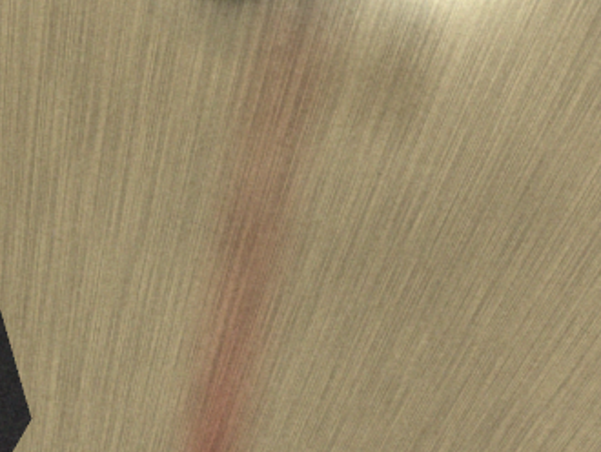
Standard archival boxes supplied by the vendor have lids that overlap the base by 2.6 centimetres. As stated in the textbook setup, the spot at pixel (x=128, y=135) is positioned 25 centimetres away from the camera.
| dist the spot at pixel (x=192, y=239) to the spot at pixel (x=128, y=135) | 5.4 centimetres |
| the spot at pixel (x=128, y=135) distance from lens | 25 centimetres |
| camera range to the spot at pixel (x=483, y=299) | 28.6 centimetres |
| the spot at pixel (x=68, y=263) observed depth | 28.2 centimetres |
